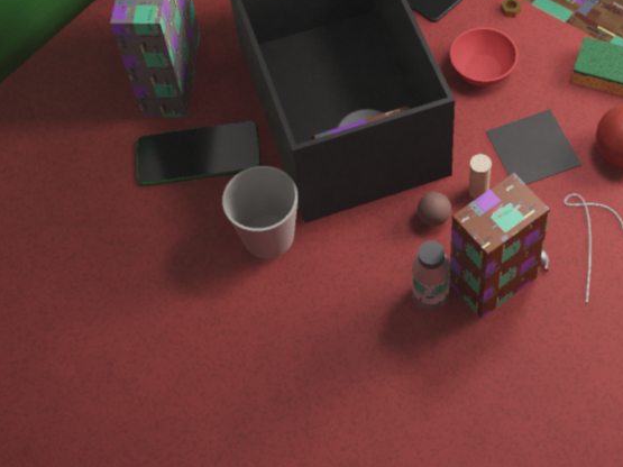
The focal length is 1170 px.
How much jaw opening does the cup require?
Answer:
Measured across, the cup comes to 0.09 m.
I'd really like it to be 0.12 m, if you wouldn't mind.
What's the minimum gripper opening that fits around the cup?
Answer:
The span of the cup from edge to edge is 0.09 m.
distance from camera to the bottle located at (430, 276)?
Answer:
The bottle located at (430, 276) is at a depth of 1.34 m.
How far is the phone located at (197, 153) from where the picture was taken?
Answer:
Measured from the camera, the phone located at (197, 153) is 1.53 m away.
